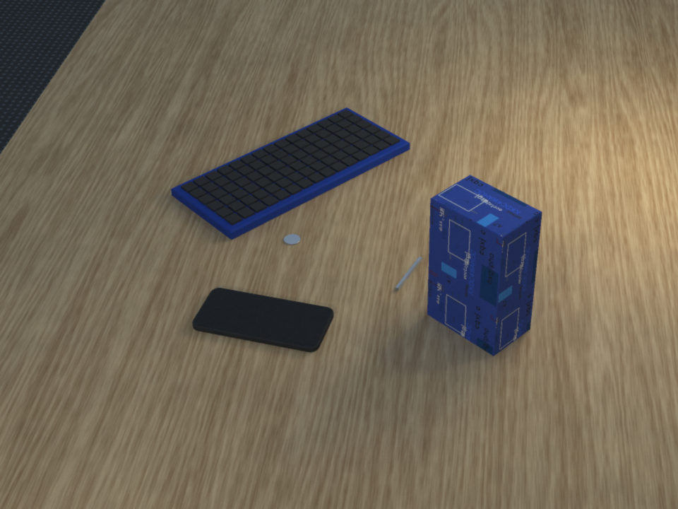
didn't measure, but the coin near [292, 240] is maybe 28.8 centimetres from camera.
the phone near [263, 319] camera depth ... 124.5 centimetres
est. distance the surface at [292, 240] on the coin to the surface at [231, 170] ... 16 centimetres
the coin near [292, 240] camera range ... 137.1 centimetres
